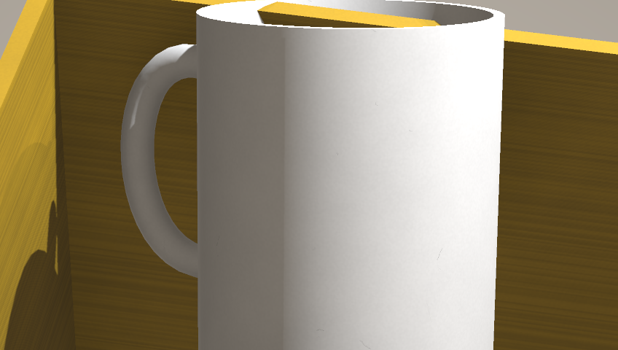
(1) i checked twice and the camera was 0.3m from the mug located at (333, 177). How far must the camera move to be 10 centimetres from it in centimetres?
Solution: 20 centimetres
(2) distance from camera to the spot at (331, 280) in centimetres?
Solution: 30.4 centimetres
